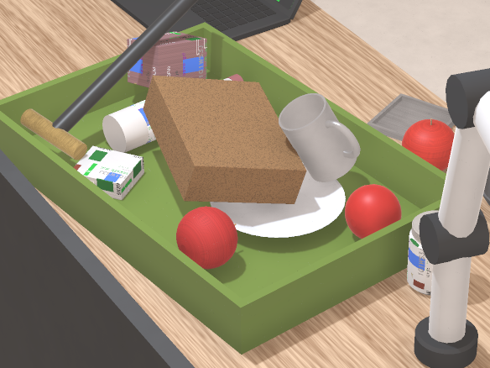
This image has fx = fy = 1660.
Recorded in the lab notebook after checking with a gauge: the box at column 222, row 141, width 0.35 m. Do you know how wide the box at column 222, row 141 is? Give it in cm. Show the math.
Actual size = 35.0 cm (given)
No estimate is needed, so the answer is 35.0 cm.
